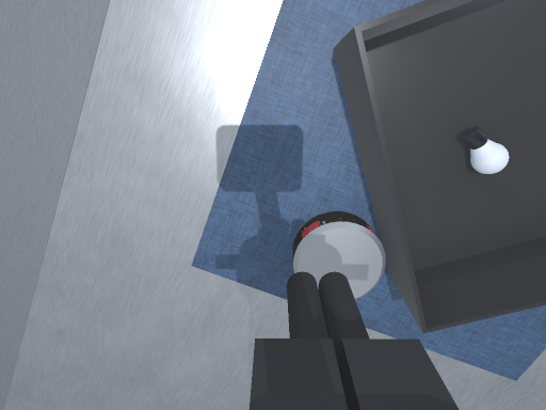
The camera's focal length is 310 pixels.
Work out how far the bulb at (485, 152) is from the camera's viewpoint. 253 millimetres.
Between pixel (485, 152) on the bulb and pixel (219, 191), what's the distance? 234 millimetres.
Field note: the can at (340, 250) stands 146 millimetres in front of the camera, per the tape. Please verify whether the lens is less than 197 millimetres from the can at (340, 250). Yep.
